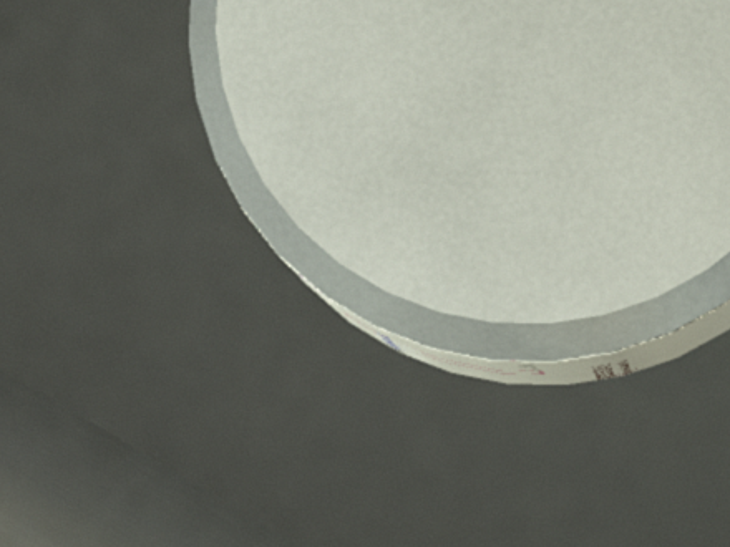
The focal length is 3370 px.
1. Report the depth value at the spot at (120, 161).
roughly 59.6cm
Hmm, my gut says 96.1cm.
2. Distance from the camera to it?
roughly 59.6cm
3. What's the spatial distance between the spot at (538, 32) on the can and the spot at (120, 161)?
roughly 19.9cm
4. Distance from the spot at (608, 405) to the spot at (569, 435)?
roughly 0.9cm
